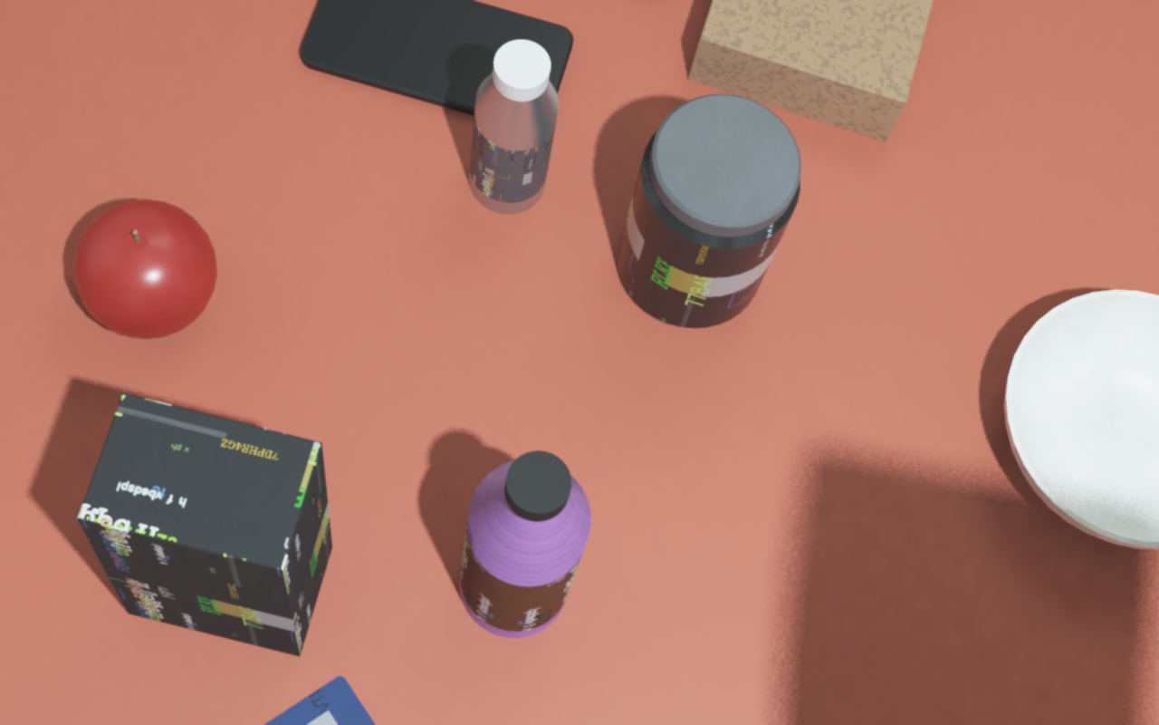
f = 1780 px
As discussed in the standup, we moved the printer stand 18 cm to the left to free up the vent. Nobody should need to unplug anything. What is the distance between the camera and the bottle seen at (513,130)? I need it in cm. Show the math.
True size: about 4.4 cm
Opposite edges: (473, 121), (553, 132)
Size in the image = sqrt((553 - 473)^2 + (132 - 121)^2) = 81 px
Distance = focal length * true size / size in the image = 1780 * 4.4 / 81 = 96.7 cm
